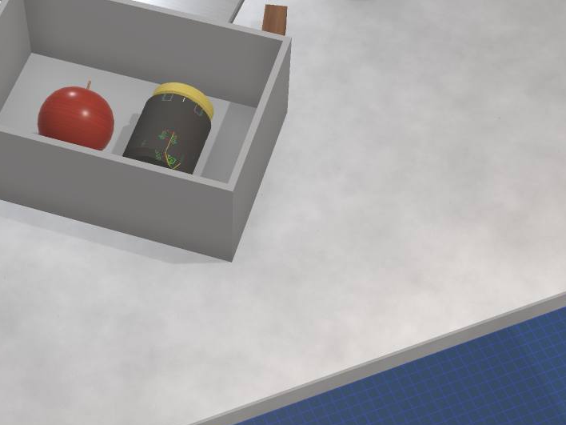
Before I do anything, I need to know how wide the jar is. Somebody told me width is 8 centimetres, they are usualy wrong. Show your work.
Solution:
Distance from the camera: about 147.8 cm
Opposite edges: (140, 114), (205, 141)
Size in the image = sqrt((205 - 140)^2 + (141 - 114)^2) = 70 px
Focal length: about 1460 px
Real size = distance from the camera * size in the image / focal length = 147.8 * 70 / 1460 = 7.1 cm
